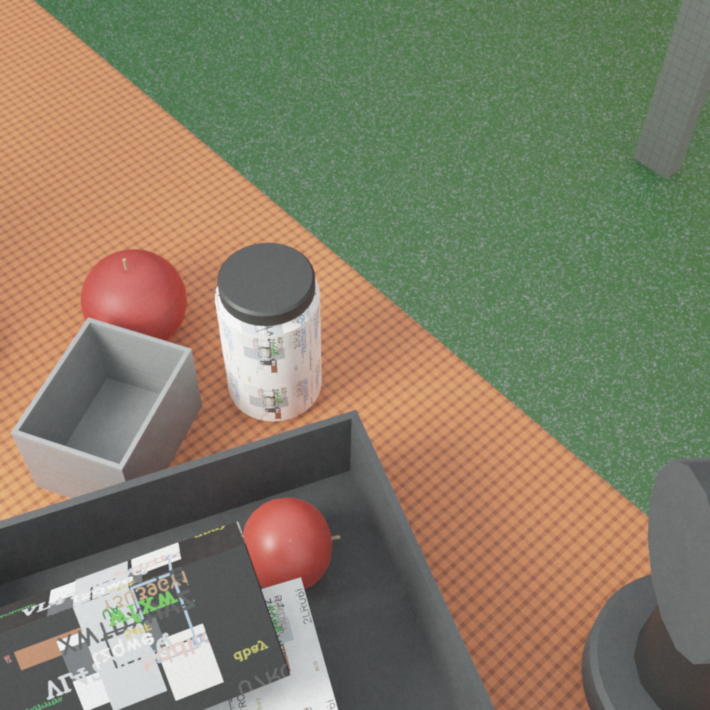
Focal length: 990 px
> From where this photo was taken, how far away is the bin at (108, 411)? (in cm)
About 78 cm
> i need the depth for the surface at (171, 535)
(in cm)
About 72 cm
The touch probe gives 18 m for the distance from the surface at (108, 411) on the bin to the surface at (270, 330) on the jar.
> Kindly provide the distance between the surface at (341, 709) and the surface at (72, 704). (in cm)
About 18 cm
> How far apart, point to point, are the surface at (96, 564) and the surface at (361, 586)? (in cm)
About 19 cm
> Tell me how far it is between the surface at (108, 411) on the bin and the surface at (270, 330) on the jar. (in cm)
It looks closer to 18 cm, so I'd double-check that 18 m.
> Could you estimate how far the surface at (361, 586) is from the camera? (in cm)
About 70 cm
